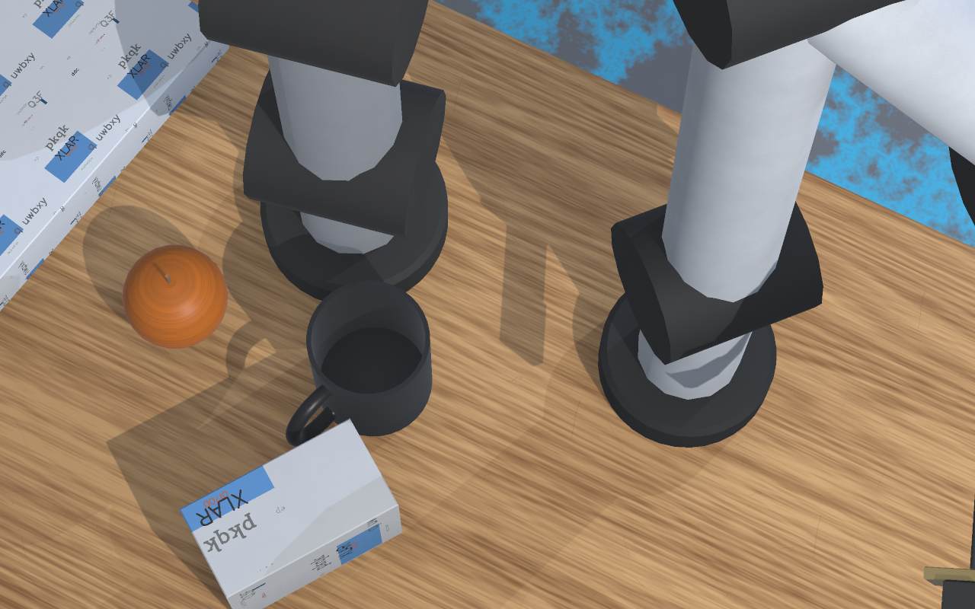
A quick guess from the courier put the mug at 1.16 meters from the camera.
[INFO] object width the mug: 0.08 meters
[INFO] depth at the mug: 1.46 meters
